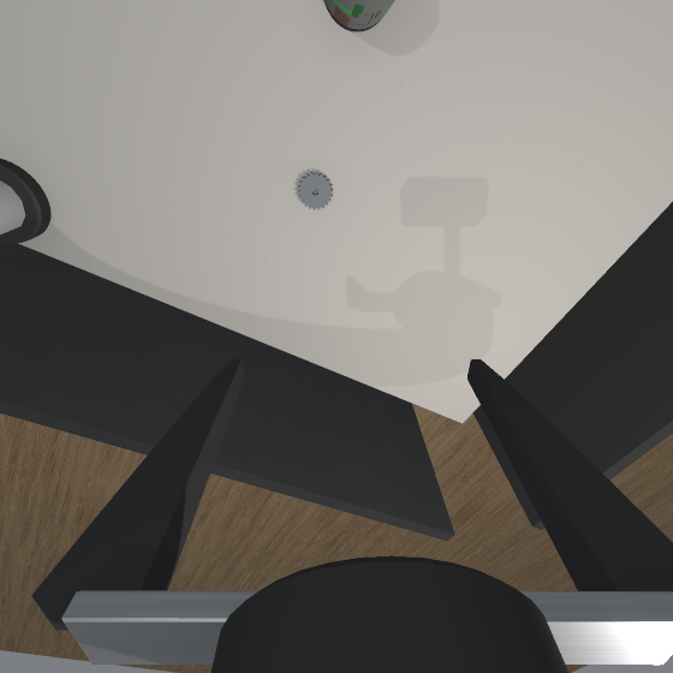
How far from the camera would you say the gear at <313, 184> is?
42.4 centimetres
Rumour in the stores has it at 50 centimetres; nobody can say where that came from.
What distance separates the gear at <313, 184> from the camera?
42.4 centimetres
